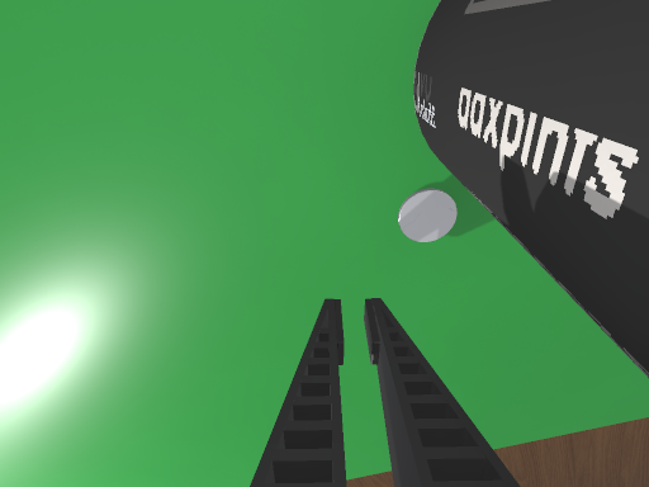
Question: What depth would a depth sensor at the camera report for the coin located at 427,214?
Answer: 12.4 cm

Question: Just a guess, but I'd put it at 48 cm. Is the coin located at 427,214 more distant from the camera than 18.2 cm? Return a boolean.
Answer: false

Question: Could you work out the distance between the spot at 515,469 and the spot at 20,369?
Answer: 182.9 cm

